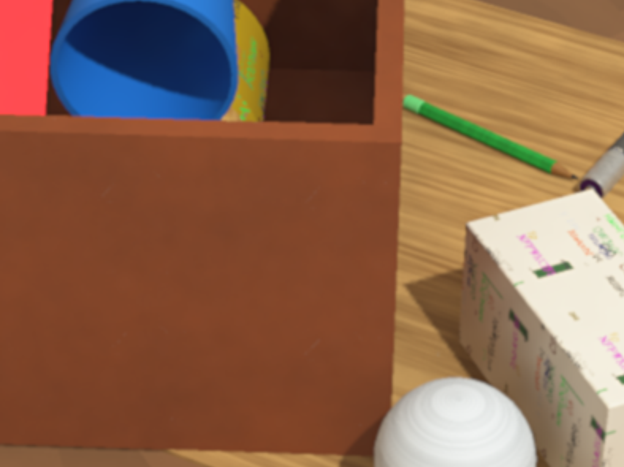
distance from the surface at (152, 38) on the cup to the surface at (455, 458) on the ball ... 275 millimetres
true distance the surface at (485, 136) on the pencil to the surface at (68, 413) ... 294 millimetres
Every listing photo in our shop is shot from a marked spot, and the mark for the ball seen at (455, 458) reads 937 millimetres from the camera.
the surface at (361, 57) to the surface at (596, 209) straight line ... 235 millimetres
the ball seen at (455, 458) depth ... 937 millimetres
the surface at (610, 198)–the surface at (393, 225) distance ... 253 millimetres
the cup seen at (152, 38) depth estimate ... 1097 millimetres
